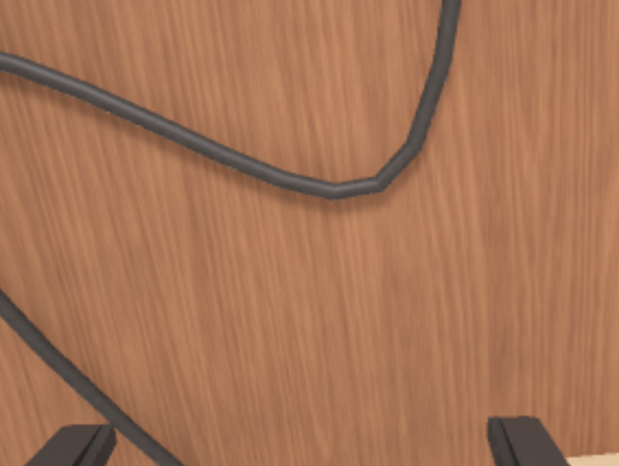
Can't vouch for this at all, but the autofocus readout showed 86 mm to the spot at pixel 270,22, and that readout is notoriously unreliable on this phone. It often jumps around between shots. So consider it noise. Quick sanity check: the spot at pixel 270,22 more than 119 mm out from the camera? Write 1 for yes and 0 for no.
1
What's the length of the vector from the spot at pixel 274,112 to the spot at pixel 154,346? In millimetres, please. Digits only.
85
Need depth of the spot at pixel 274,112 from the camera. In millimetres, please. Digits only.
171
